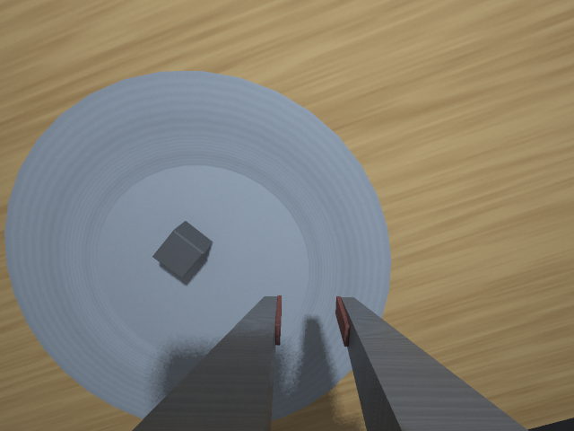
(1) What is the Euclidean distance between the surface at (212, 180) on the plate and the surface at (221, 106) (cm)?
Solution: 4.7 cm
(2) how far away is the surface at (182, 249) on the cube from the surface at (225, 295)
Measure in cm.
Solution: 5.4 cm
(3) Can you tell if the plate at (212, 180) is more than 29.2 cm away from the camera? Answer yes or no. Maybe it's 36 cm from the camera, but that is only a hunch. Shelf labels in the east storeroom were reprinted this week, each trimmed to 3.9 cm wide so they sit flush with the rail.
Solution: no
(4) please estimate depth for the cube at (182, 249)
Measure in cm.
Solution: 18.5 cm
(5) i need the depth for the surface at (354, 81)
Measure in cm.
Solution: 18.7 cm
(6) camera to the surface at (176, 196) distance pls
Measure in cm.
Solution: 20.1 cm
